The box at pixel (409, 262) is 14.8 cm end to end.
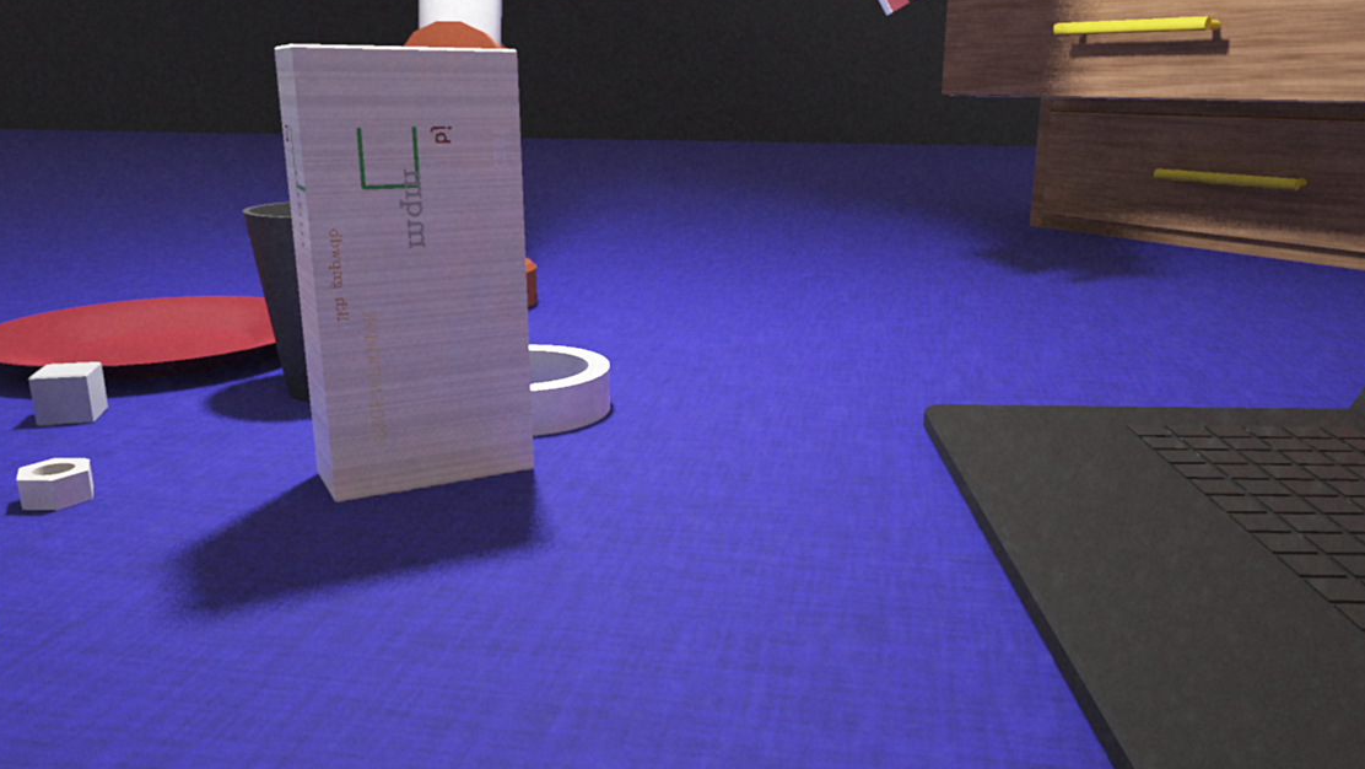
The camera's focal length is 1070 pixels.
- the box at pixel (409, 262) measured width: 7.5 cm.
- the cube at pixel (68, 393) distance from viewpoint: 44.4 cm.
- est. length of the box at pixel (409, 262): 14.8 cm.
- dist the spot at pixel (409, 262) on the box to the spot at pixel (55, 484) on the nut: 13.8 cm.
